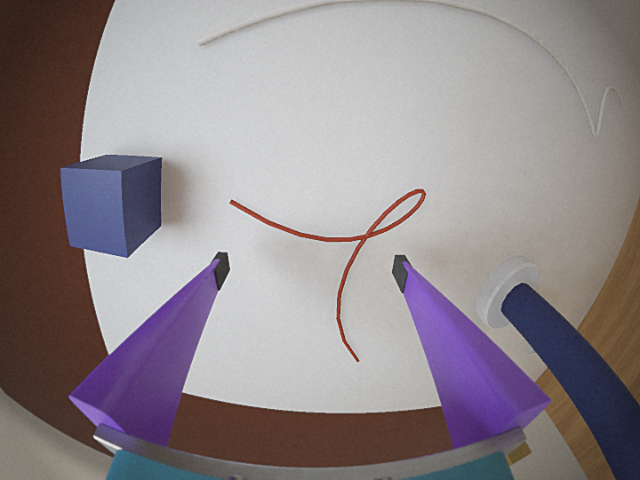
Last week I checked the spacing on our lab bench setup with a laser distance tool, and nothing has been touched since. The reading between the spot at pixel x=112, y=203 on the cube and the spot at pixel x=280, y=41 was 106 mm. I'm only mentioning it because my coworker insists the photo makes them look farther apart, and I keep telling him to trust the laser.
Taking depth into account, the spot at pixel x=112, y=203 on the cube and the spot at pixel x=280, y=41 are 106 mm apart.
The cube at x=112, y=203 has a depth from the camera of 85 mm.
